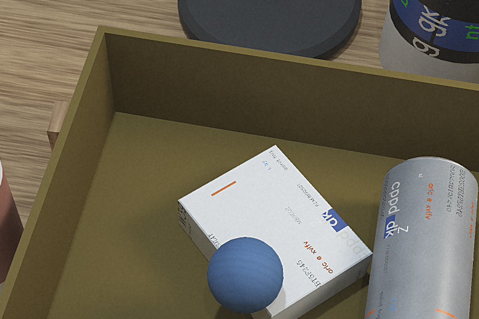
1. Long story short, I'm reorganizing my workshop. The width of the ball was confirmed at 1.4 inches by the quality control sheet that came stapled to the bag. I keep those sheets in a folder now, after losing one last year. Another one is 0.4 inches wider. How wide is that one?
1.8 inches.
